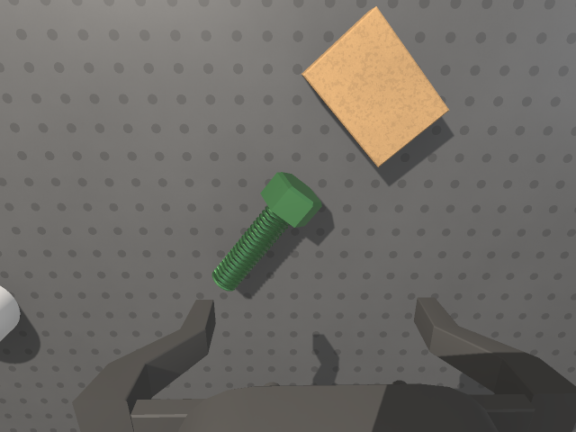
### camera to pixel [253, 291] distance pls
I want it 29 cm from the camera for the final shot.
28 cm from the camera.

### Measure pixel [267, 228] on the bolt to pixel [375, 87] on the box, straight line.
Roughly 10.3 cm in a straight line.

